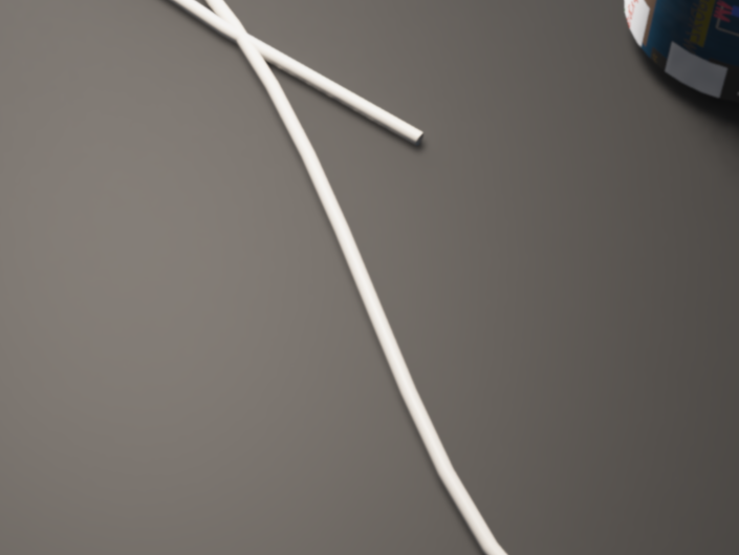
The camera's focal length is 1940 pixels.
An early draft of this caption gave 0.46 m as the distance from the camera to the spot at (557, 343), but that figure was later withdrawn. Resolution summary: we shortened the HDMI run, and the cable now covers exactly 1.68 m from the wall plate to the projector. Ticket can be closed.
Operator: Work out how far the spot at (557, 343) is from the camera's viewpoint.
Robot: Its depth is about 0.422 m.
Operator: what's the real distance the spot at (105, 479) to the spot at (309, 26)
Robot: roughly 0.137 m
